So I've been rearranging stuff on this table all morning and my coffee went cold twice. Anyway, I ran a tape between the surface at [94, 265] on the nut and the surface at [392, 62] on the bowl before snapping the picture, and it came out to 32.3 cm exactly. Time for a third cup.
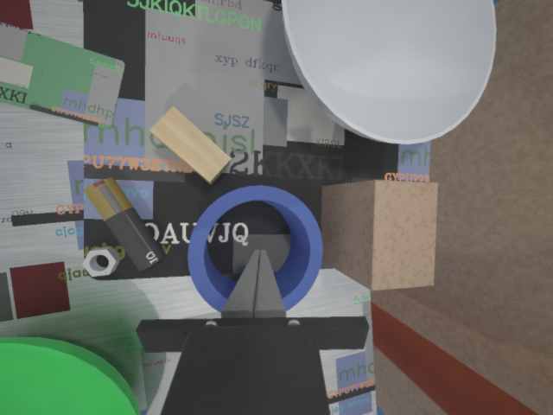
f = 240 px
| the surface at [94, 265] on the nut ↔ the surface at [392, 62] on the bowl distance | 32.3 cm |
